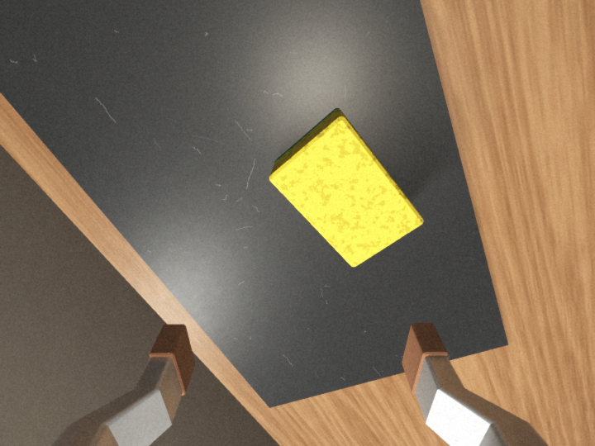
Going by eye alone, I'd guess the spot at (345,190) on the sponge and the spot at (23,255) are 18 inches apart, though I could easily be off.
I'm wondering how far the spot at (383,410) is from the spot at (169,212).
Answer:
13.3 inches.
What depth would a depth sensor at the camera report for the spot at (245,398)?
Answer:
15 inches.
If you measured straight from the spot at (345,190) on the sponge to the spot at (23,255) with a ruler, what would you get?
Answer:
21.7 inches.
